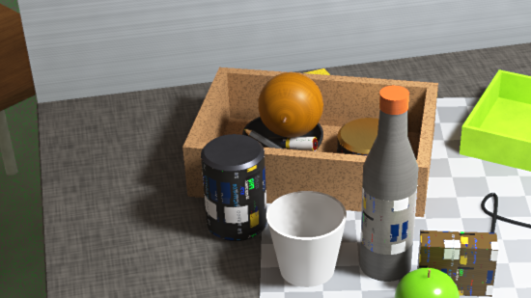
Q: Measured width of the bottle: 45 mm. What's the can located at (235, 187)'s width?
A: 55 mm.
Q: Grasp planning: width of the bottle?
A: 45 mm.
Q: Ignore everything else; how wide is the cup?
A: 61 mm.
